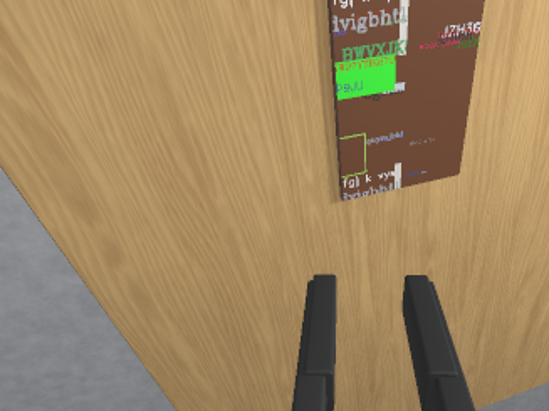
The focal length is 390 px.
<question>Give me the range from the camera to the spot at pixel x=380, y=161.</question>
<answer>43.1 cm</answer>
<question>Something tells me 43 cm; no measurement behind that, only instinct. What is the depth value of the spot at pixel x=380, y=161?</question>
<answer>43.1 cm</answer>
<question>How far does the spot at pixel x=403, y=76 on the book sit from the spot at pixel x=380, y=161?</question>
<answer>9.7 cm</answer>
